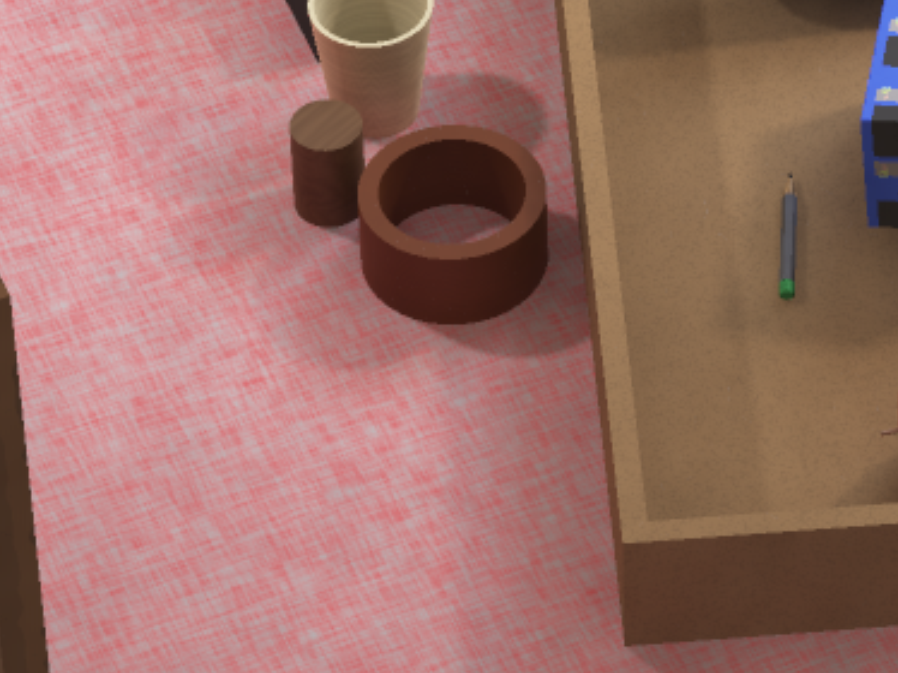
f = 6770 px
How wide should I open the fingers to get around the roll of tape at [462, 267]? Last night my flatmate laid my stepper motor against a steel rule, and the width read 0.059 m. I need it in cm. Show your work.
Depth ≈ 345.8 cm
Endpoints: (358, 224), (546, 224)
Span in pixels = 546 − 358 = 188 px
Physical span = depth × span in pixels / focal length = 345.8 × 188 / 6770 = 9.6 cm
